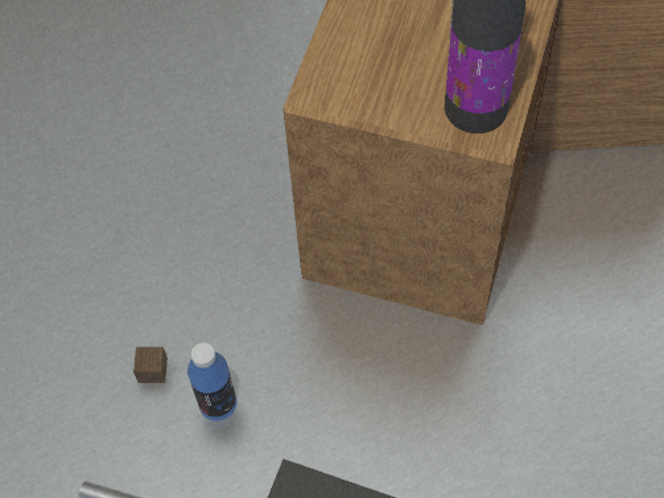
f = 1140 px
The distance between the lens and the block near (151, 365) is 1.62 m.
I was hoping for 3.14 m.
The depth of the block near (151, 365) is 1.62 m.
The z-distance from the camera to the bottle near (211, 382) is 1.51 m.
